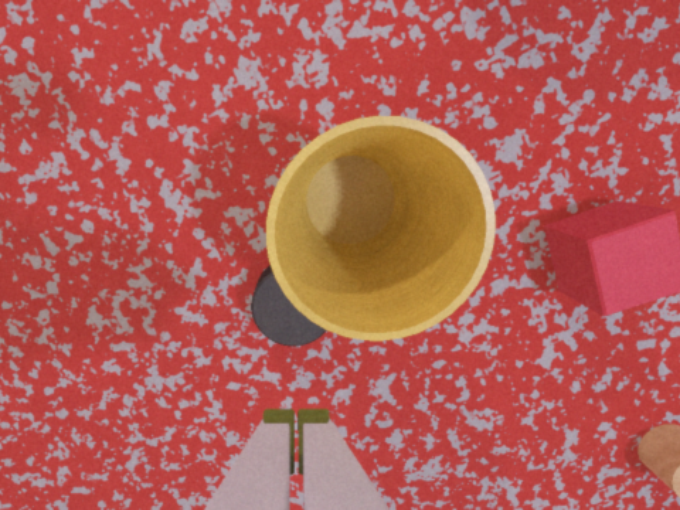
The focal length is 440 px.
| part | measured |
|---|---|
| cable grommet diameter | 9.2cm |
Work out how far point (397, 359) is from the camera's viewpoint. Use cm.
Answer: 28.2
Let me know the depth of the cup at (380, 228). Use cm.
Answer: 25.7
